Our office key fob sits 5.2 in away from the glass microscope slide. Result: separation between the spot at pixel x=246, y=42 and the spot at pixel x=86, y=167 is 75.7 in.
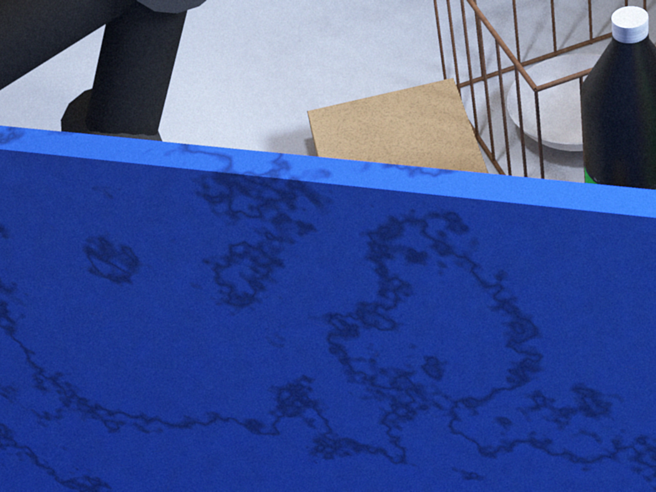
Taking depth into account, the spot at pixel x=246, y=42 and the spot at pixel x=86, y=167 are 75.7 in apart.
